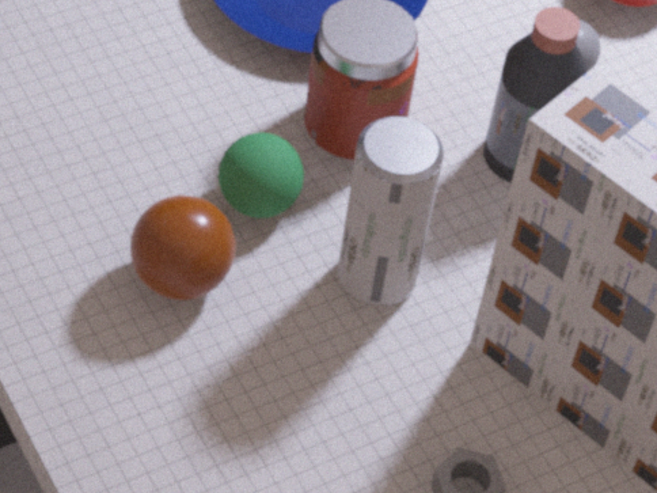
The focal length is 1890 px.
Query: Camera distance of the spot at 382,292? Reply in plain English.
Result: 1219 millimetres.
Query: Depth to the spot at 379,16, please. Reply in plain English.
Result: Roughly 1260 millimetres from the viewpoint.
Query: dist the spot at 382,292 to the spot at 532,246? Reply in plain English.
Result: 138 millimetres
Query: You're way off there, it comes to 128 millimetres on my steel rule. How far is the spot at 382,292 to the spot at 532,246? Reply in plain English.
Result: 128 millimetres
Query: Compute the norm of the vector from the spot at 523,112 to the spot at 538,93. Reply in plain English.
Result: 21 millimetres
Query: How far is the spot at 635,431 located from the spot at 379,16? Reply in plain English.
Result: 303 millimetres
